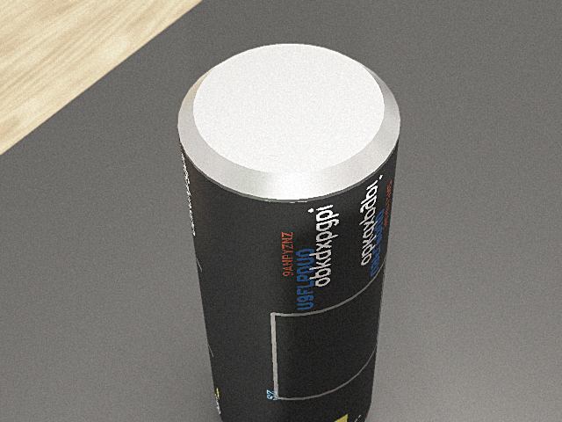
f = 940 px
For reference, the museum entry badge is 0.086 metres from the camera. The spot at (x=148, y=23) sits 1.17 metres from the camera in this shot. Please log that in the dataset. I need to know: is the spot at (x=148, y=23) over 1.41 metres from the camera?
No.
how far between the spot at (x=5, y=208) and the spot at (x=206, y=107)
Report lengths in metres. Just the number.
0.14
